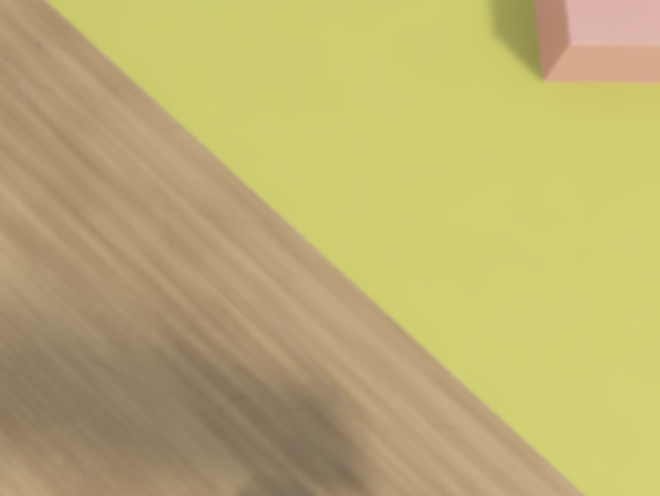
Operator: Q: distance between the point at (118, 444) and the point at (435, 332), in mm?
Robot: They're about 86 millimetres apart.
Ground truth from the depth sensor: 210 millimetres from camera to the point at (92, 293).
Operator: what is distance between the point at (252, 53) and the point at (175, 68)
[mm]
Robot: 22 millimetres
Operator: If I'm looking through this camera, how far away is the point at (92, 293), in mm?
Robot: Based on your figure, 210 millimetres.
